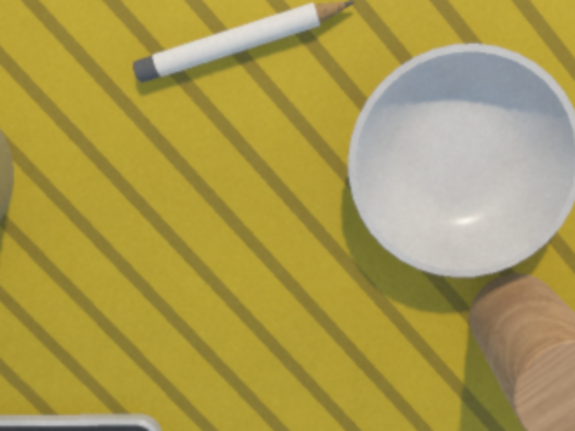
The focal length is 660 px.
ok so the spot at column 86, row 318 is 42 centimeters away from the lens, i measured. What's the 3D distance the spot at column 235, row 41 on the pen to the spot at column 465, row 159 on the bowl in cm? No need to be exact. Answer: About 15 centimeters
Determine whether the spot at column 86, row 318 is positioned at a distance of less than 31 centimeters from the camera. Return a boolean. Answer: False
